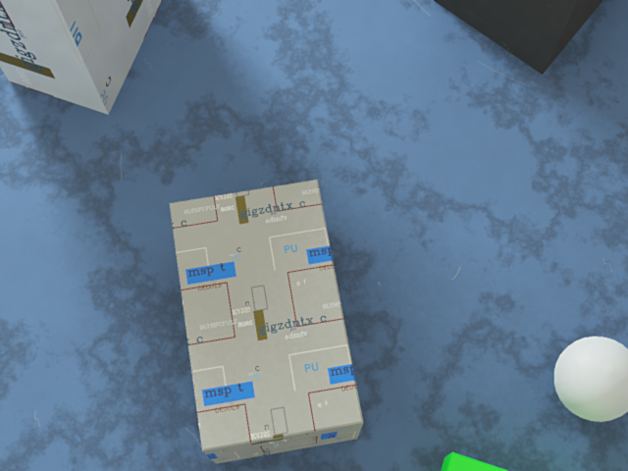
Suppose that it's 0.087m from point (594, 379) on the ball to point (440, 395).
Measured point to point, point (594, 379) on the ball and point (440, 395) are 0.087m apart.
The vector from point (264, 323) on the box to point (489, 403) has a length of 0.145m.
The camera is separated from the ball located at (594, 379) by 0.491m.
